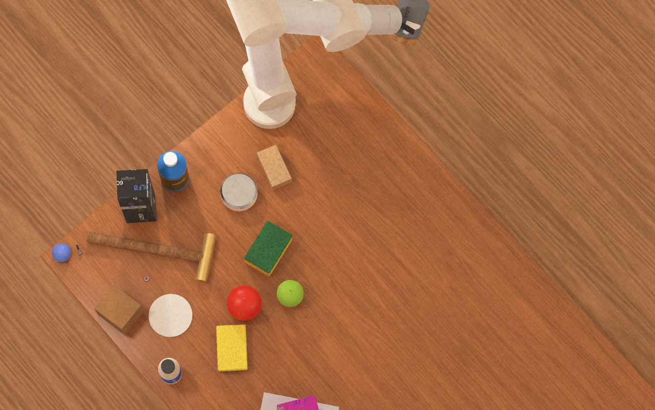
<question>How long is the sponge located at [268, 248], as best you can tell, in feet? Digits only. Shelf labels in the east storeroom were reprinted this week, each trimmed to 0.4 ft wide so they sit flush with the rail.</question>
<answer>0.4</answer>
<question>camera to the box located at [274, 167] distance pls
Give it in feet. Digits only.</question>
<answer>10.9</answer>
